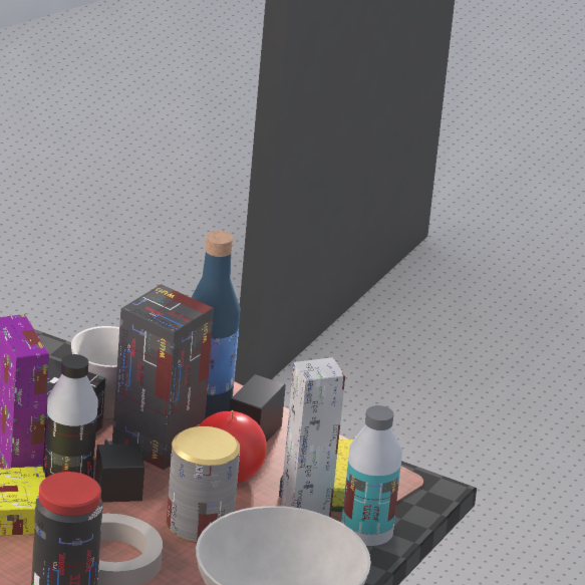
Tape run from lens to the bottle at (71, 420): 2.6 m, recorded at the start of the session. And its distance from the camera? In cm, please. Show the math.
Distance = 260.0 cm (your figure)
No estimate is needed, so the answer is 260.0 cm.
